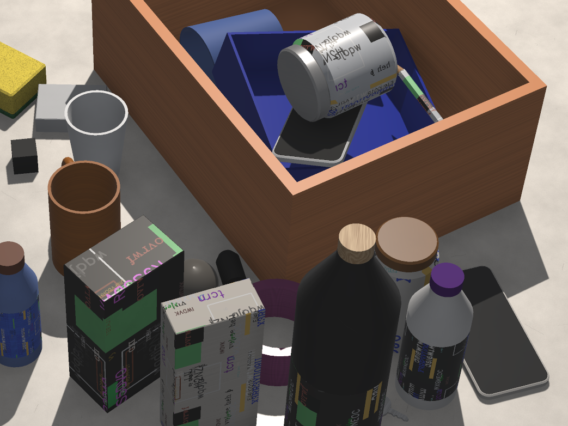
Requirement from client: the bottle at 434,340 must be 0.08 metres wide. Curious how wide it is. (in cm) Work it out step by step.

Distance from the camera ≈ 162.7 cm
Edge pixels: (404, 329), (466, 342)
Size in the image = √((466 - 404)² + (342 - 329)²) = 63 px
Focal length ≈ 1760 px
Physical size = distance from the camera · size in the image / focal length = 162.7 · 63 / 1760 = 5.8 cm
